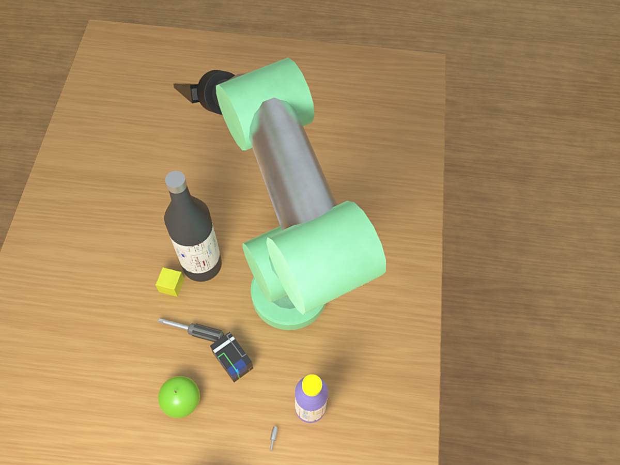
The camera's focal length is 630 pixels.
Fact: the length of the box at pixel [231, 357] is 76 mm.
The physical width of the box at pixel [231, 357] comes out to 44 mm.
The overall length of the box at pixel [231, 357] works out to 76 mm.
